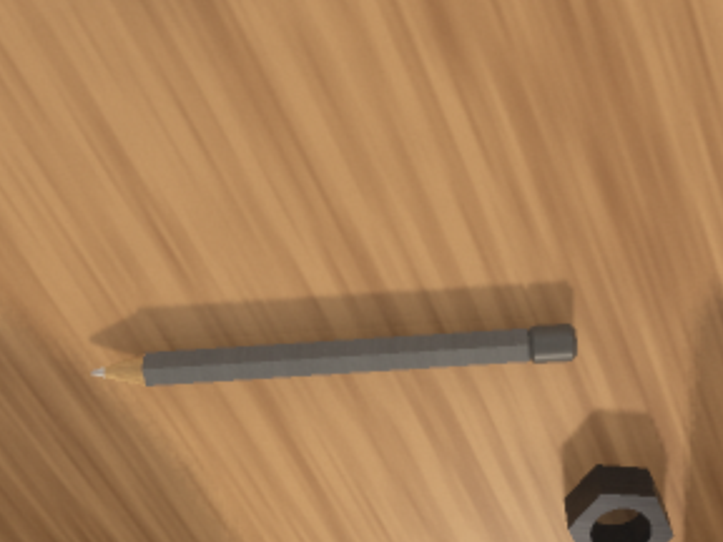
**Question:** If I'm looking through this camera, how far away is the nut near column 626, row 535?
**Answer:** 19.8 centimetres

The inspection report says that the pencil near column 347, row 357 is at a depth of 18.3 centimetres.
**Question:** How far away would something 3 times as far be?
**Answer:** 54.9 centimetres

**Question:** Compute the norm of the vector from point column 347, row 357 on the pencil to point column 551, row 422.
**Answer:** 4.4 centimetres

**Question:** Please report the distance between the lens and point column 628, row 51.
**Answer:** 16.1 centimetres

